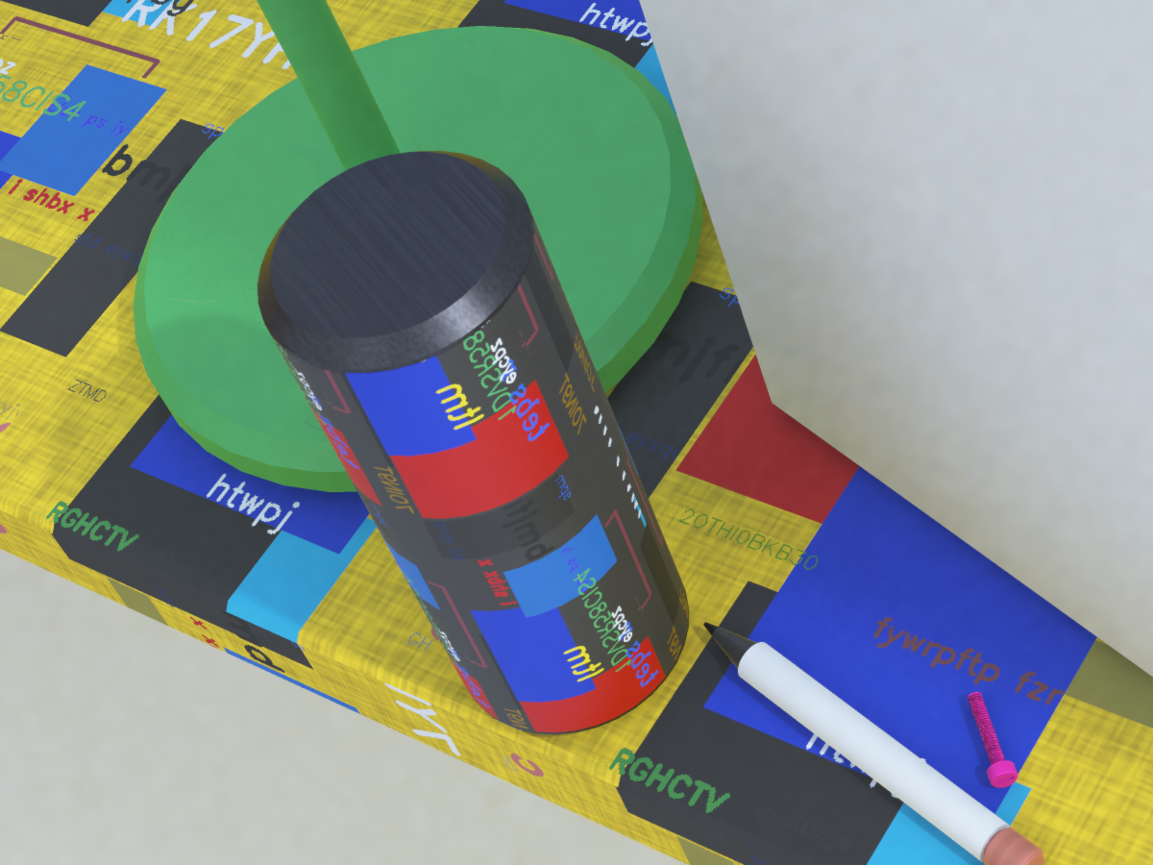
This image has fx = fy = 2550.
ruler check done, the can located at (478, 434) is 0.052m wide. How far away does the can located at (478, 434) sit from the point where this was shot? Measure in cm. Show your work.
Real size ≈ 5.2 cm (given)
Edges: (360, 495), (605, 393)
Size in pixels = √((605 − 360)² + (495 − 393)²) = 265 px
Distance = focal length × real size ÷ size in pixels = 2550 × 5.2 ÷ 265 = 50.0 cm
